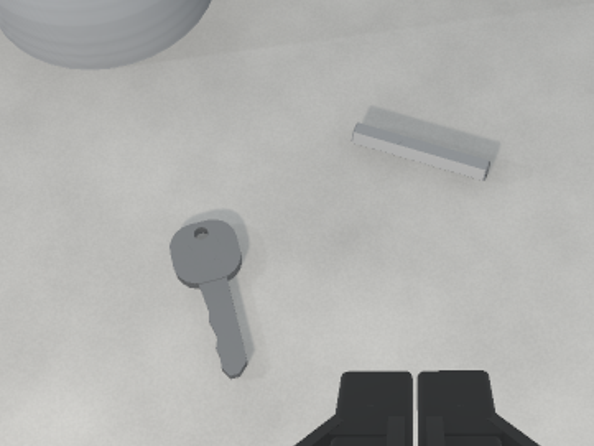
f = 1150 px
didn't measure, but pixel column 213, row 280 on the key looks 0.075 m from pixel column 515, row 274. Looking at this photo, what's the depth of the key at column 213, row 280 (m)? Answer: 0.315
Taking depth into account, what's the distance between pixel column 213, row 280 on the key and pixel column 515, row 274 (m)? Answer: 0.083
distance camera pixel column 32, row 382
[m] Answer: 0.308
